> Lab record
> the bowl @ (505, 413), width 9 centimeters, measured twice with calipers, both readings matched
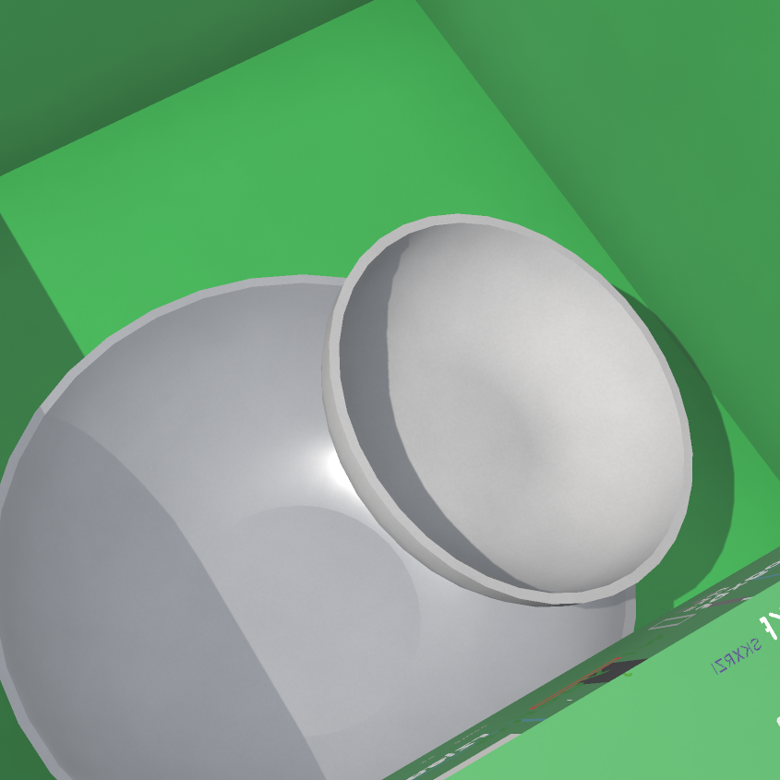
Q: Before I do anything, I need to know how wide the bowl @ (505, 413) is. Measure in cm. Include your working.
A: True size ~ 9.0 cm (as stated)
No estimate is needed, so the answer is 9.0 cm.
